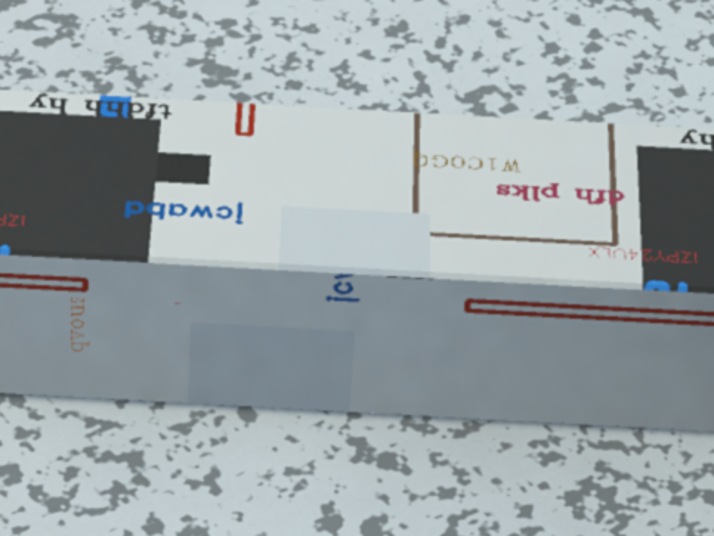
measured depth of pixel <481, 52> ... 81.3 centimeters
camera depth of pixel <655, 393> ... 72.8 centimeters
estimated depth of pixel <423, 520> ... 71.4 centimeters
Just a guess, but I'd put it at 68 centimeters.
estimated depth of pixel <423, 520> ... 71.4 centimeters
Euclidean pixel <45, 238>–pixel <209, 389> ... 4.2 centimeters
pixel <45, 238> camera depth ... 71.2 centimeters
